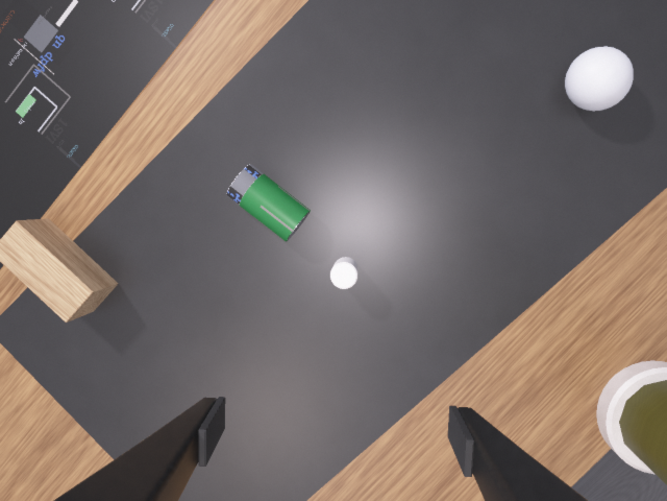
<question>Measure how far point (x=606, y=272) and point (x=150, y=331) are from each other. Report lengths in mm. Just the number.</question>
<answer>391</answer>
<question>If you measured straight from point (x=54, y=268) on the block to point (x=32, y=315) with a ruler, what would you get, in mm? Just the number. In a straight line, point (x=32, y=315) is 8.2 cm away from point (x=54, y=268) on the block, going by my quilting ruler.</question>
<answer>82</answer>
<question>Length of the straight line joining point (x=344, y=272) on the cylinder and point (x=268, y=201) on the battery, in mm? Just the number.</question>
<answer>82</answer>
